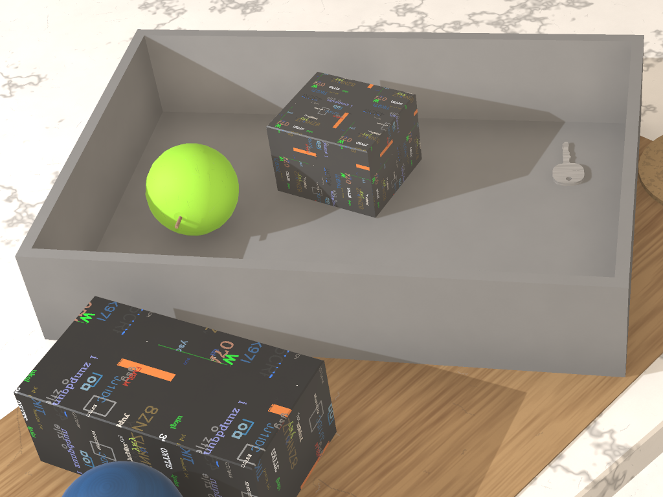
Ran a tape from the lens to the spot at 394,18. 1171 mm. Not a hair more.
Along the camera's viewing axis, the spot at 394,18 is 1171 mm out.
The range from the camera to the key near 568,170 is 982 mm.
